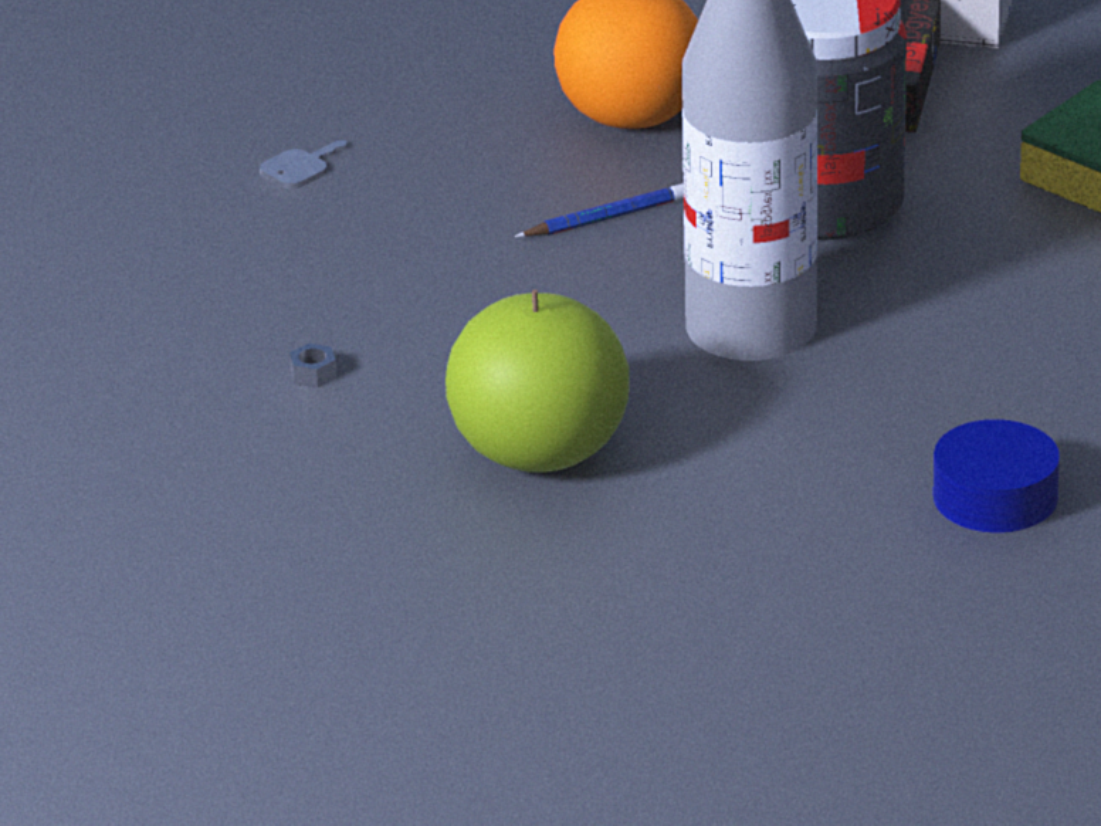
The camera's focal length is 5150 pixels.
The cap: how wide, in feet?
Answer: 0.2
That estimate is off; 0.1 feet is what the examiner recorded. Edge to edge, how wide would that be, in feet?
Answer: 0.1
